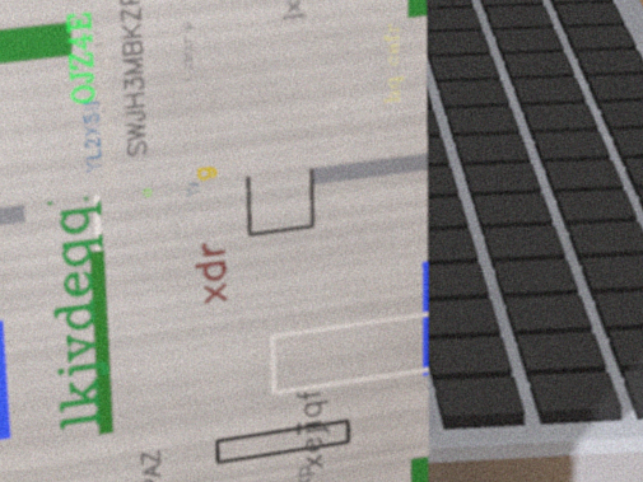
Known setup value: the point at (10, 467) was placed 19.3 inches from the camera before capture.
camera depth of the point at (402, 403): 20 inches
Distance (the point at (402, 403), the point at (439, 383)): 3.7 inches
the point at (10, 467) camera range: 19.3 inches
